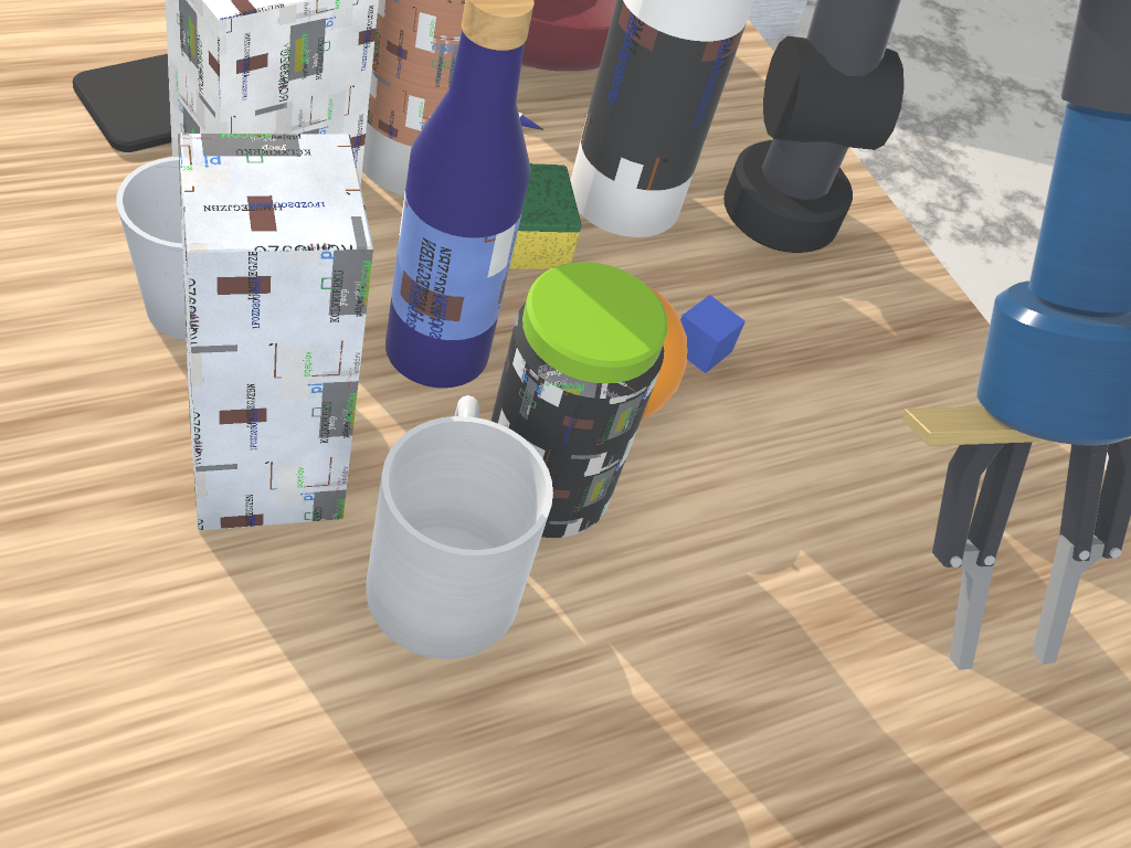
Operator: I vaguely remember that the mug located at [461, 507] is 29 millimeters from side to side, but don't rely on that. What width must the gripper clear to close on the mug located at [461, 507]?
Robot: 73 millimeters
